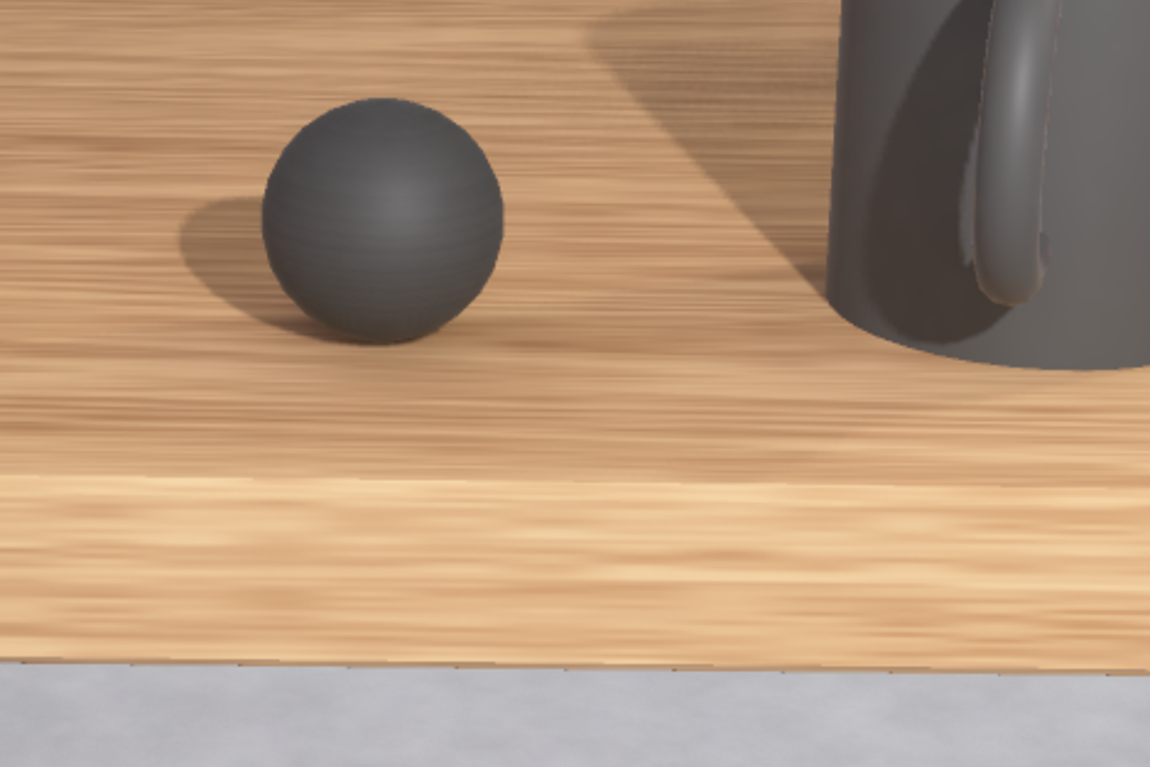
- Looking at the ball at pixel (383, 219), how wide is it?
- 39 mm
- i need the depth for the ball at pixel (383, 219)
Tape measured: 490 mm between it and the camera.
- 490 mm
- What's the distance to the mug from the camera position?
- 490 mm
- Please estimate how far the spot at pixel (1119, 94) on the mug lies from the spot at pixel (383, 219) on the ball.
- 117 mm
